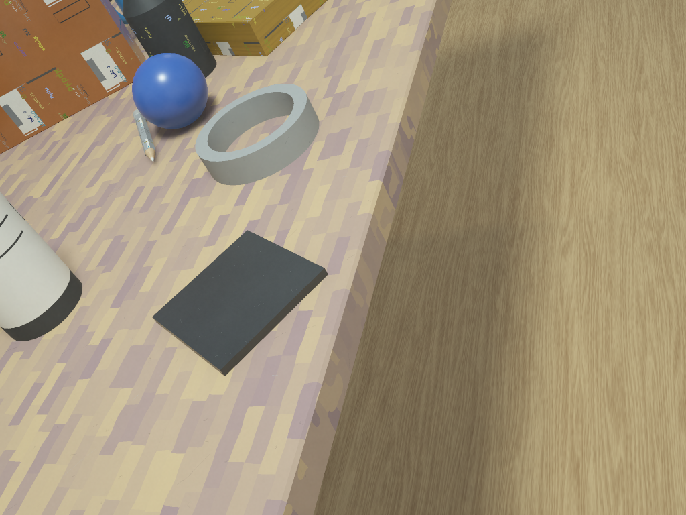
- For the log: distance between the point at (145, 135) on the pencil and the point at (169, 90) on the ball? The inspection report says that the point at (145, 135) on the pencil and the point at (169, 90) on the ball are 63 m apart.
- That 63 m doesn't fit this picture. I'd estimate 63mm.
